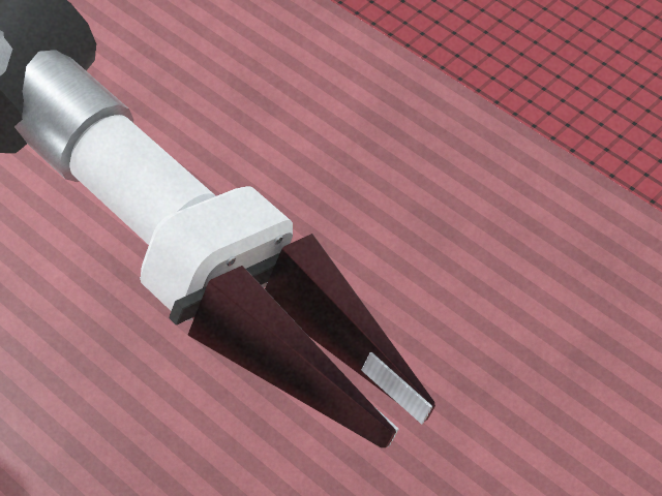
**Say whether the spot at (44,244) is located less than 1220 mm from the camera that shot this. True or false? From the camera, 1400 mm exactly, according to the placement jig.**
False

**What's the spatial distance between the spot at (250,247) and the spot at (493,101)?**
2381 mm

